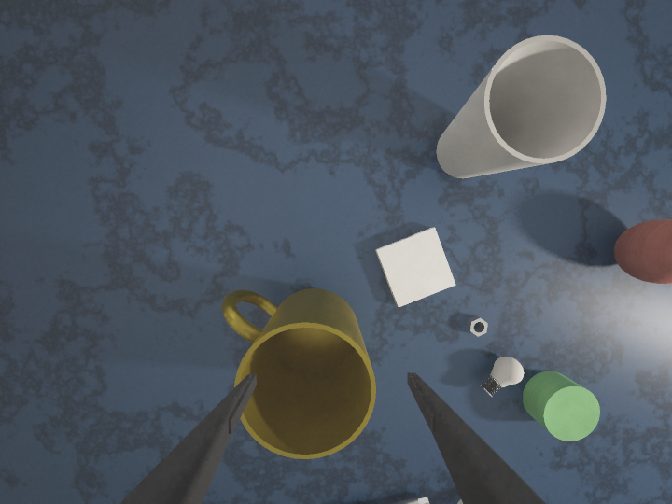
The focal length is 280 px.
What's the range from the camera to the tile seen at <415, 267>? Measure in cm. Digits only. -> 26.1
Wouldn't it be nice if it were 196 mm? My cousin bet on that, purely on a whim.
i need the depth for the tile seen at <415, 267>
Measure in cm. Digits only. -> 26.1
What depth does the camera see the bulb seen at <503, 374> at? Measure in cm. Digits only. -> 25.8
